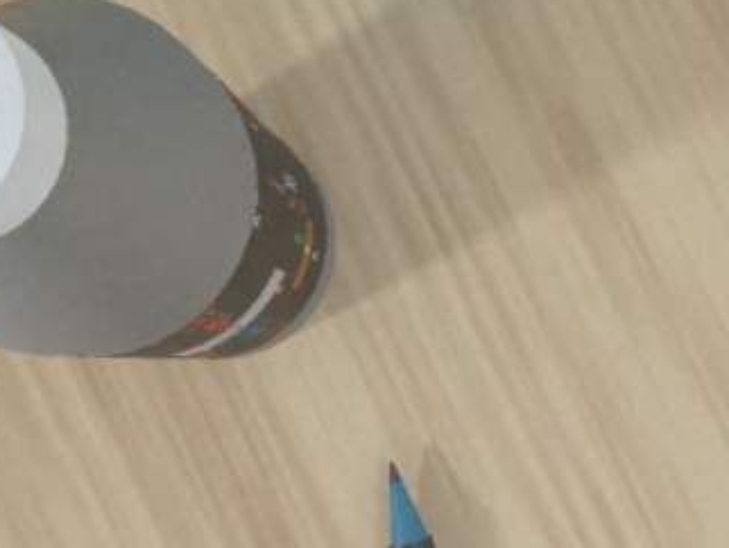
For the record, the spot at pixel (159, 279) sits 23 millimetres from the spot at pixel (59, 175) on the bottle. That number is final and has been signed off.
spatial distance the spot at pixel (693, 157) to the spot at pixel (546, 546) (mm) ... 90
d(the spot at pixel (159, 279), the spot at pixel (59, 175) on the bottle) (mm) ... 23
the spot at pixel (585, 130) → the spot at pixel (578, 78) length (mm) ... 11
